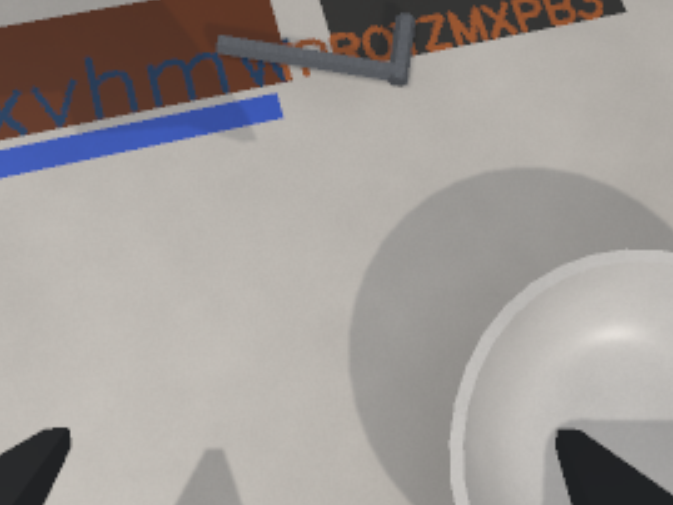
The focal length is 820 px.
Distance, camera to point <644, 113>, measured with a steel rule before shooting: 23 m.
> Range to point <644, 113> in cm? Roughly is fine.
23 m can't be right. It looks like about 23 cm.
